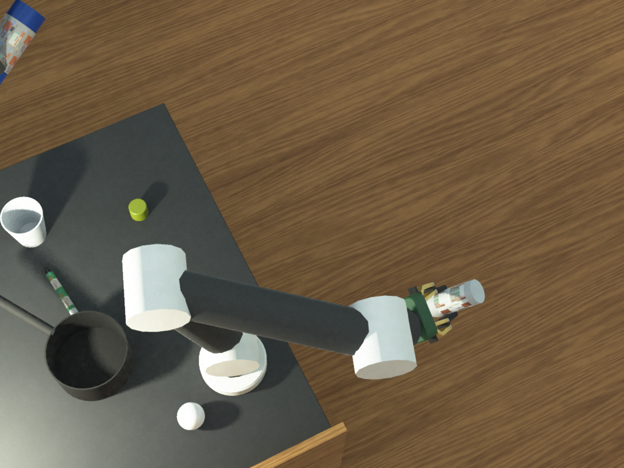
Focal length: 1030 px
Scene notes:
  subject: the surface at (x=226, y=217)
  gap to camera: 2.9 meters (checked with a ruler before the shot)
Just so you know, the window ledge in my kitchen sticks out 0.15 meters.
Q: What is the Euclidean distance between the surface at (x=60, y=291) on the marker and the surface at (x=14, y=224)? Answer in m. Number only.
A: 0.18
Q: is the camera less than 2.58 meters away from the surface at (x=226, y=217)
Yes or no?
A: No.
